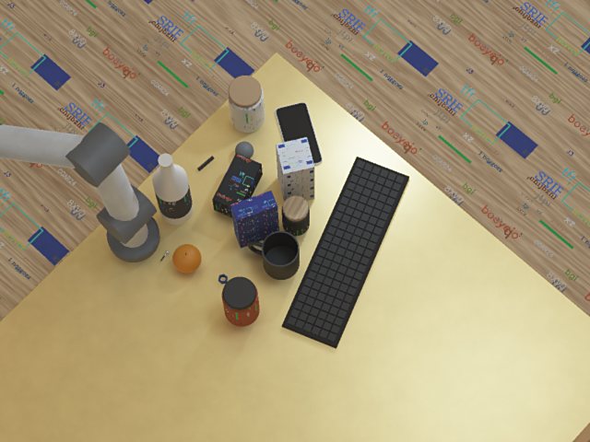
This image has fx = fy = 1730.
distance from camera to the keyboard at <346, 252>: 3.84 meters
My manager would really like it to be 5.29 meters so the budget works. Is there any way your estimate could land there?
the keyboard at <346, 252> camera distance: 3.84 meters
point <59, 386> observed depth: 3.76 meters
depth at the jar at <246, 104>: 3.81 meters
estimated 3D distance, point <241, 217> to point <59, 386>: 0.55 meters
